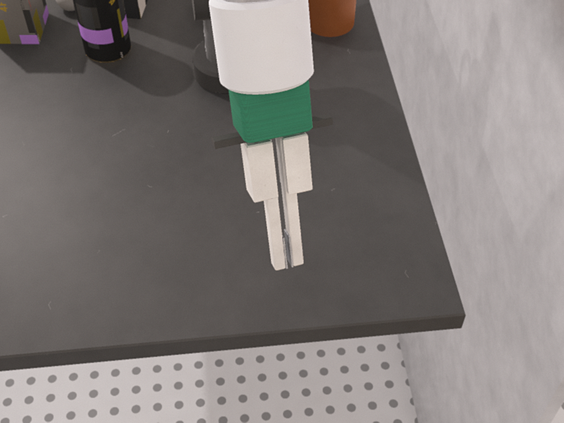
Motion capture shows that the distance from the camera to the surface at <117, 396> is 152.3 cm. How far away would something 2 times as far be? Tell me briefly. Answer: That comes to 304.6 cm.
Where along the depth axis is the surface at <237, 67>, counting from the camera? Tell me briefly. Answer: 44.2 cm from the camera.
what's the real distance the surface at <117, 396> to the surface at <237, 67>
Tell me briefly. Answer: It comes to 120.3 cm.
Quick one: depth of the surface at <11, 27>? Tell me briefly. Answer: 93.5 cm.
